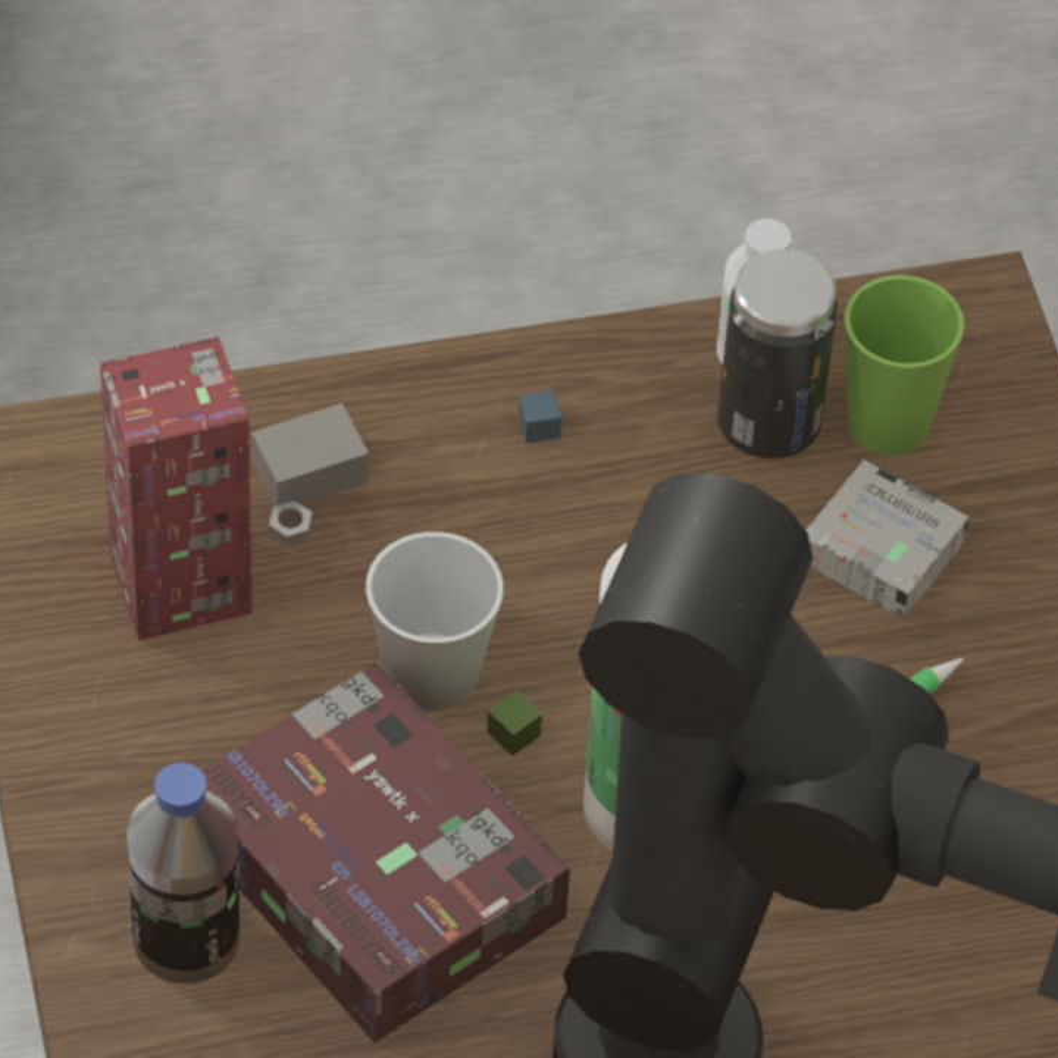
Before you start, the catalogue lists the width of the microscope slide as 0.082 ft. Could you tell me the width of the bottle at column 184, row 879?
0.2 ft
